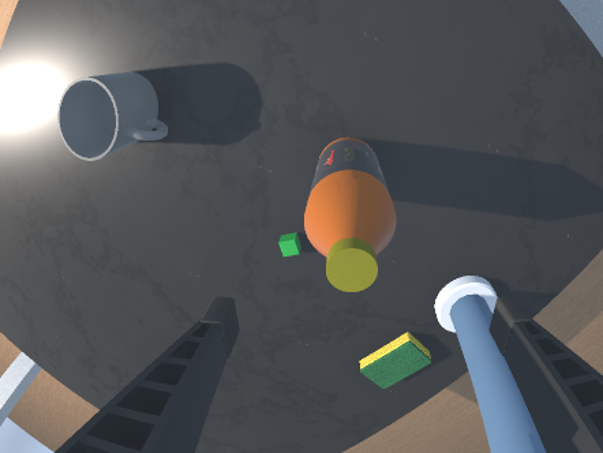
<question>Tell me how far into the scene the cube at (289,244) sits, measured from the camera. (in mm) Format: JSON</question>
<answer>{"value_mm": 428}</answer>
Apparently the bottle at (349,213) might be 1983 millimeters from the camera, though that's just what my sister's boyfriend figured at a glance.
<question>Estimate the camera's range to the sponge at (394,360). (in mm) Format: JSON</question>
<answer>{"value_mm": 489}</answer>
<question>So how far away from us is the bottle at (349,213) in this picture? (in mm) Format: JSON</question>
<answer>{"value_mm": 227}</answer>
